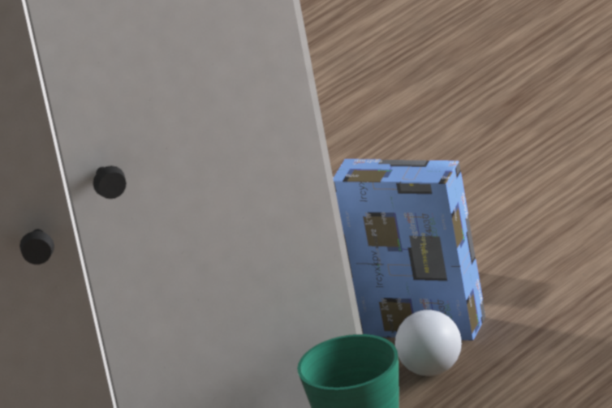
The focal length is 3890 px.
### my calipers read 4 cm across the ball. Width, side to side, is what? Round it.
4 cm

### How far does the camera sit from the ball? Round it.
239 cm

